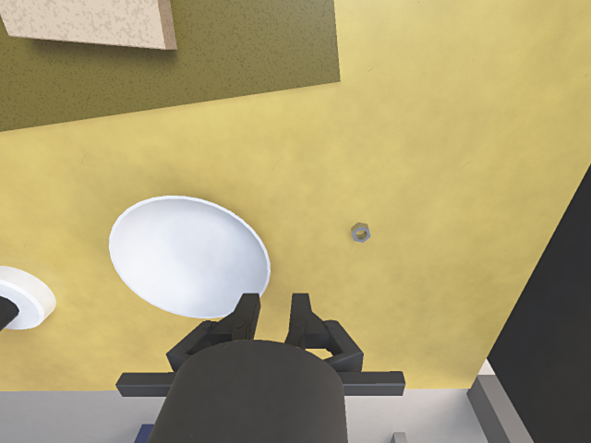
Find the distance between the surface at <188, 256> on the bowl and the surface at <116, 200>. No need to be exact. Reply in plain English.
Straight-line distance, the surface at <188, 256> on the bowl to the surface at <116, 200>: 9 centimetres.

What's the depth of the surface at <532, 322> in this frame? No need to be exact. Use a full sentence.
Measured from the camera, the surface at <532, 322> is 42 centimetres away.

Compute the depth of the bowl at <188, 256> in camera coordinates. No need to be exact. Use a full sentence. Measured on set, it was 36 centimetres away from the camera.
Relative to the camera, the bowl at <188, 256> sits at a depth of 36 centimetres.

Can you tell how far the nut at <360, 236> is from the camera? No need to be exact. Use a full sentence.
The distance between the lens and the nut at <360, 236> is 33 centimetres.

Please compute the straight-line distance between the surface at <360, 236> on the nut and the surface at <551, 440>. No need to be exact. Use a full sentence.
The direct distance between the surface at <360, 236> on the nut and the surface at <551, 440> works out to 44 centimetres.

